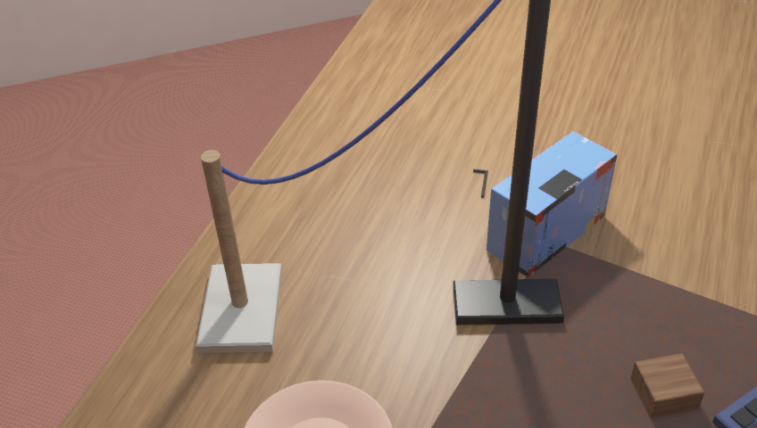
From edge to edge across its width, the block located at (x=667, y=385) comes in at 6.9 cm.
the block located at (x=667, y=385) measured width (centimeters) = 6.9
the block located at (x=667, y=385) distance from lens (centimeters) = 100.5
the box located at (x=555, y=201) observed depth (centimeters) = 112.2
